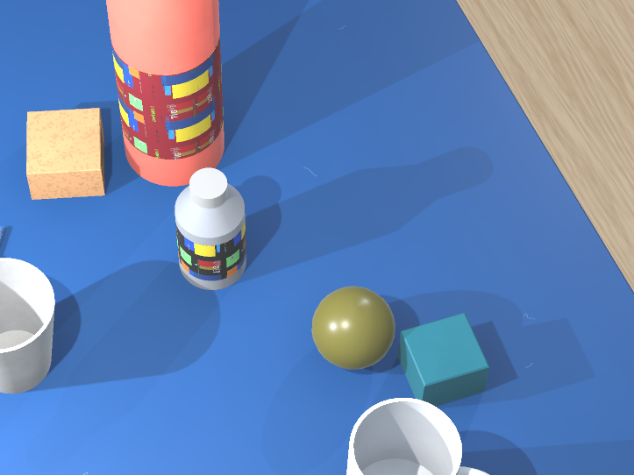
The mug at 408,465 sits 1.31m from the camera.
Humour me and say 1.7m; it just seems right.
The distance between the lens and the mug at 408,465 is 1.31m.
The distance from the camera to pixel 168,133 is 1.39m.
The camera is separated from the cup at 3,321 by 1.36m.
